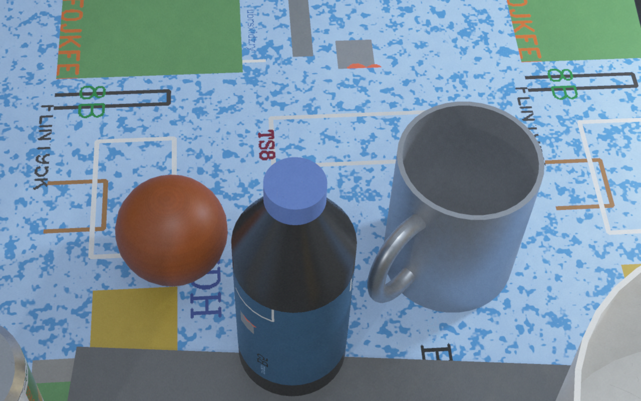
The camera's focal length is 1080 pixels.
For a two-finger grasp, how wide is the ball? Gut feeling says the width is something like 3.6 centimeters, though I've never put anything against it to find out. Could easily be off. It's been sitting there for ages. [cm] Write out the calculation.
Depth ≈ 63.5 cm
Opposite edges: (131, 270), (211, 190)
Size in the image = √((211 - 131)² + (270 - 190)²) = 113 px
Real size = depth · size in the image / focal length = 63.5 · 113 / 1080 = 6.6 cm
